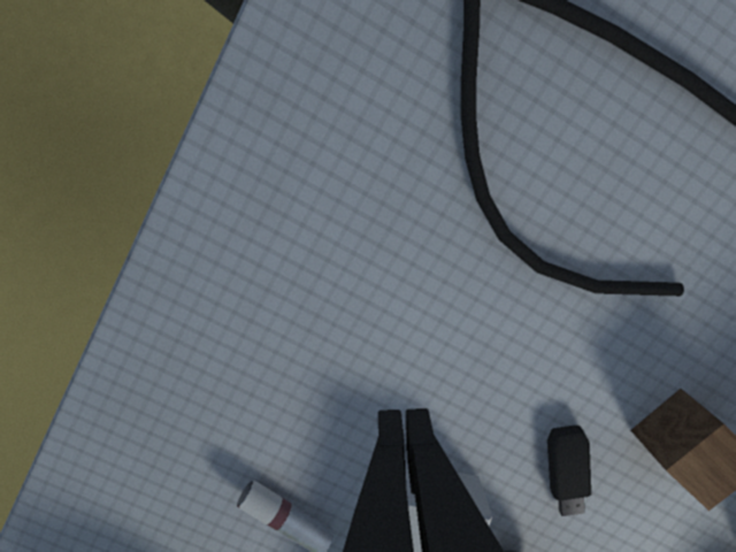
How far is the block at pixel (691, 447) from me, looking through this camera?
23.2 cm

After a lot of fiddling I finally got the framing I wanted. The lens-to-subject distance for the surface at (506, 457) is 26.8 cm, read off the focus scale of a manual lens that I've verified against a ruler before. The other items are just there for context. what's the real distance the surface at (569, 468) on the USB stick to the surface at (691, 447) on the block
5.4 cm

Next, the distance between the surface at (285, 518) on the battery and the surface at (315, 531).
1.7 cm

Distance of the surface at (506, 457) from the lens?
26.8 cm

